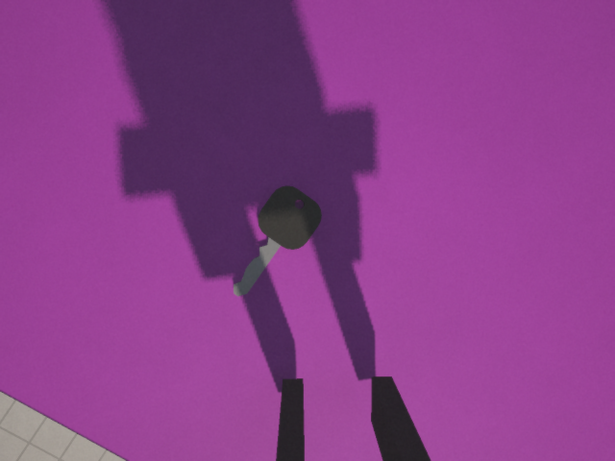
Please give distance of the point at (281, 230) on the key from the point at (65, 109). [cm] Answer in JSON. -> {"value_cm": 9.7}
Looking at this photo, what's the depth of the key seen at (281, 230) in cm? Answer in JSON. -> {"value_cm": 16.3}
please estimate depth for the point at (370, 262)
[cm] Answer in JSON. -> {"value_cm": 17.1}
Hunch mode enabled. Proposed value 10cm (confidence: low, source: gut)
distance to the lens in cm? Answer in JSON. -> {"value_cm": 17.1}
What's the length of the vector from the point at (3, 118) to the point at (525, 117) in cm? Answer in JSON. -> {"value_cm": 21.6}
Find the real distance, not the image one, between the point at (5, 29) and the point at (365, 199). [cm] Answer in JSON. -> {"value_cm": 15.6}
